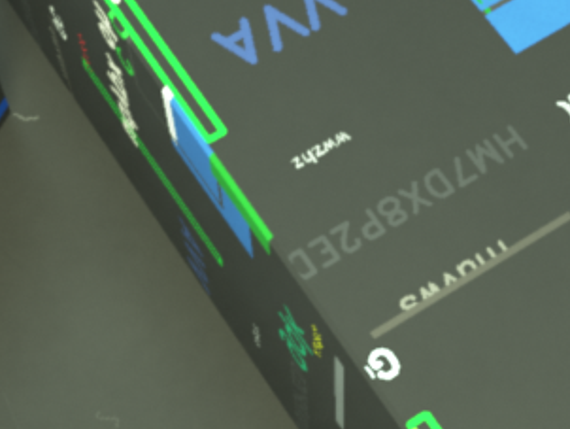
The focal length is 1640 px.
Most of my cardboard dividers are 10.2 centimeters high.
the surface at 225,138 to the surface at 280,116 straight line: 0.9 centimeters
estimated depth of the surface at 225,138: 25.1 centimeters
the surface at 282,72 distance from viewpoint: 25.7 centimeters
